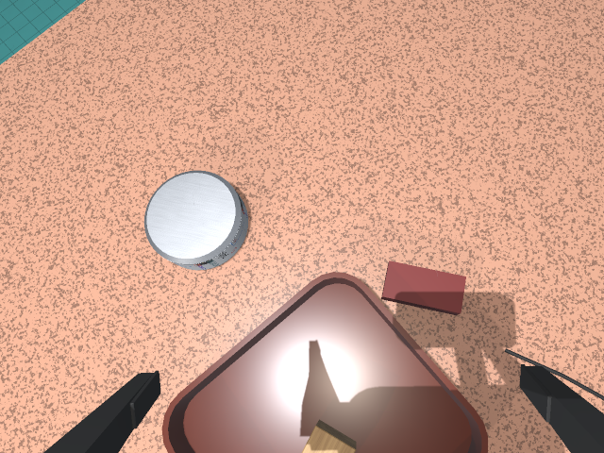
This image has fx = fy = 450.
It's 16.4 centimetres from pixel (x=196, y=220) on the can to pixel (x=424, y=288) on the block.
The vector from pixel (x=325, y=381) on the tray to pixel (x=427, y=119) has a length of 21.3 centimetres.
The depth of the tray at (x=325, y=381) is 30.8 centimetres.
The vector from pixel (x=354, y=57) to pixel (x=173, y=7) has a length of 17 centimetres.
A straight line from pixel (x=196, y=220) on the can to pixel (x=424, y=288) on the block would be 16.4 centimetres long.
